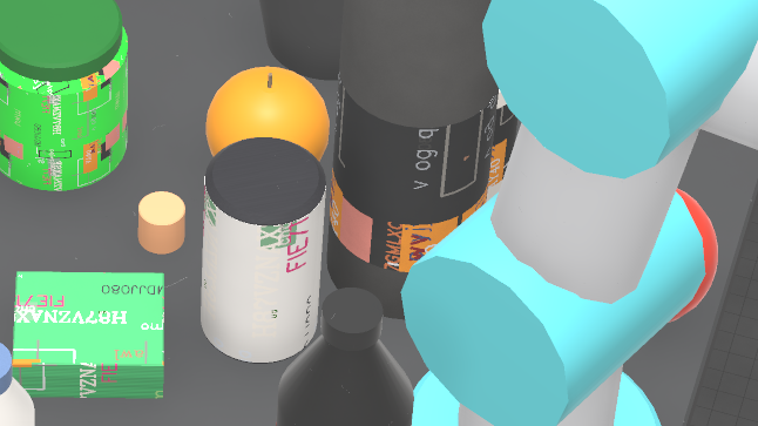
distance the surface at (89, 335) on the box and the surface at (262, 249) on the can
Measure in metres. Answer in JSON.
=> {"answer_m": 0.12}
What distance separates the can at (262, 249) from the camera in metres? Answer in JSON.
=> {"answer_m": 1.85}
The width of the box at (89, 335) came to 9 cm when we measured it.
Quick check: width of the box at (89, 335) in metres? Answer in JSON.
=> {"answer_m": 0.09}
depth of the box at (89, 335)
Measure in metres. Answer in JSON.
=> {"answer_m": 2.04}
